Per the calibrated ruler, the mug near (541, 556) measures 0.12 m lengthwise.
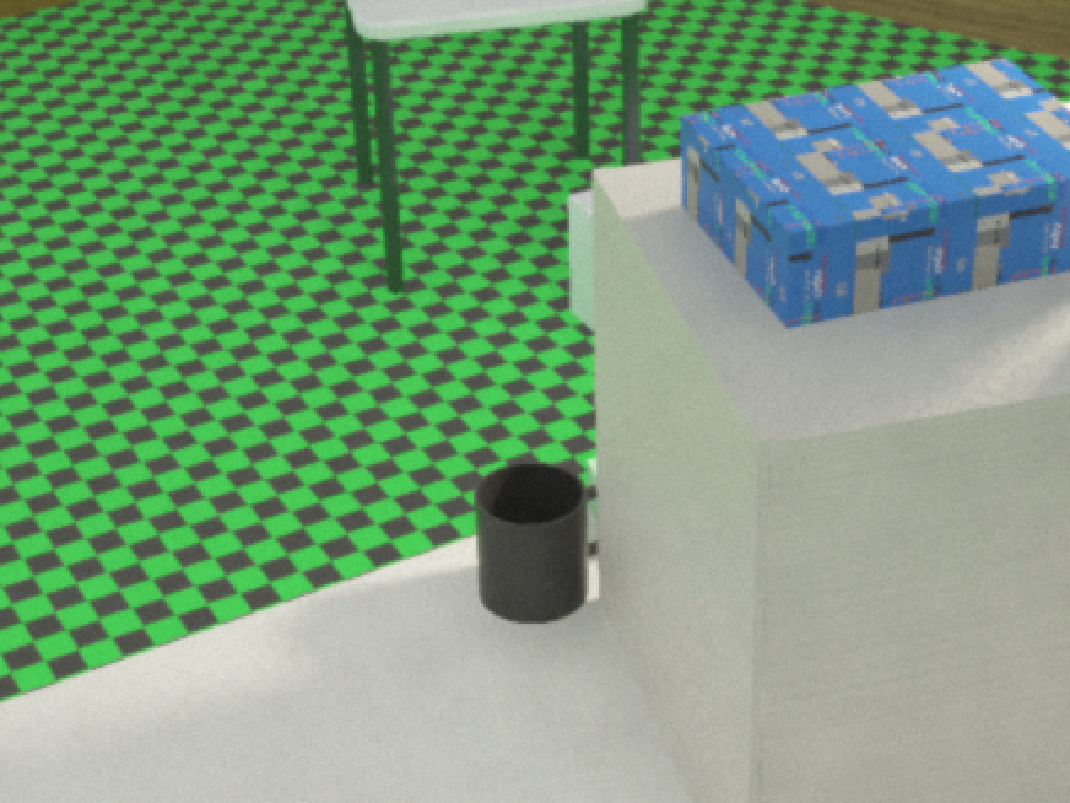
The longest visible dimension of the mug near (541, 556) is 0.12 m.
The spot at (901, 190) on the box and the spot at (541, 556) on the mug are 0.44 m apart.
